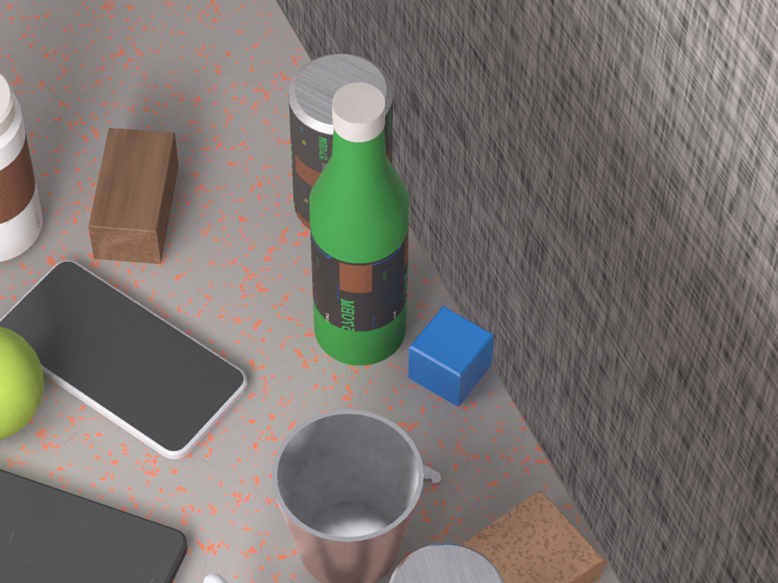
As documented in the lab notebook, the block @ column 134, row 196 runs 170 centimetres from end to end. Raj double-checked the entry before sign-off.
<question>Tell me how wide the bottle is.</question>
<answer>Around 6 centimetres, I'd say.</answer>
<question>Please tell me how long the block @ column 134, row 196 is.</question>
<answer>I think there's been a mix-up: it looks like 9 centimetres, not 170 centimetres.</answer>
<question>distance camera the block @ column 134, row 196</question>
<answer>About 150 centimetres.</answer>
